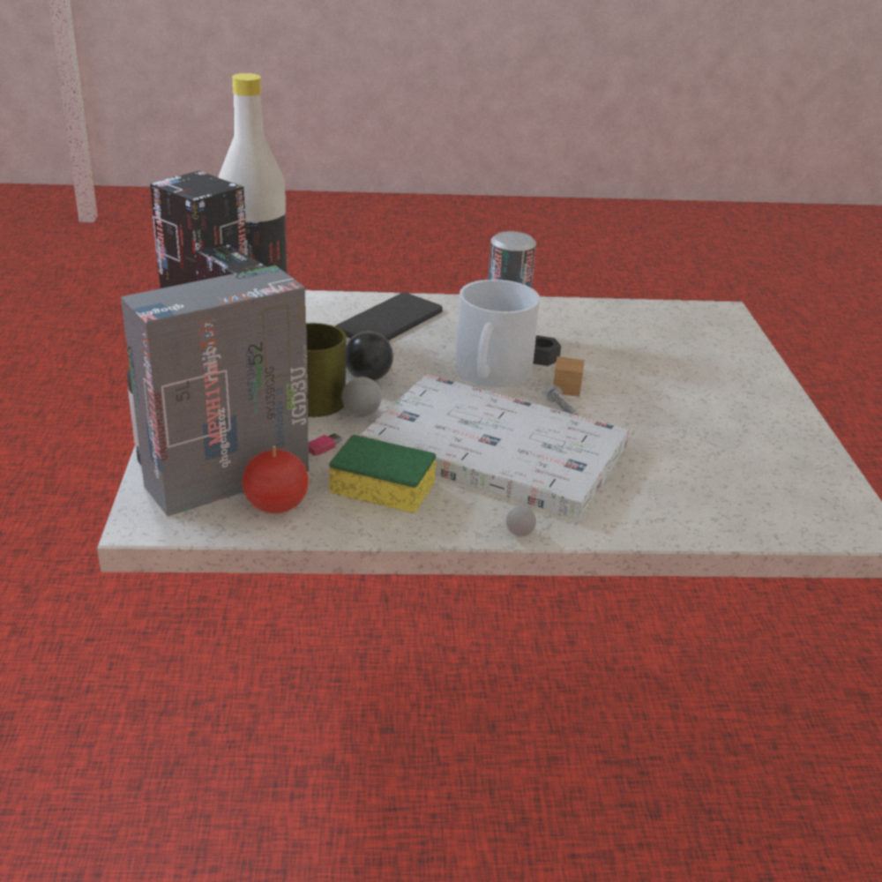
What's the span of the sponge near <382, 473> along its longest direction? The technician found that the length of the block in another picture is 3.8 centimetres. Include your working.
Depth ≈ 99.5 cm
Edges: (329, 461), (433, 485)
Span in the image = √((433 − 329)² + (485 − 461)²) = 107 px
Focal length ≈ 1050 px
Physical span = depth × span in the image ÷ focal length = 99.5 × 107 ÷ 1050 = 10.1 cm
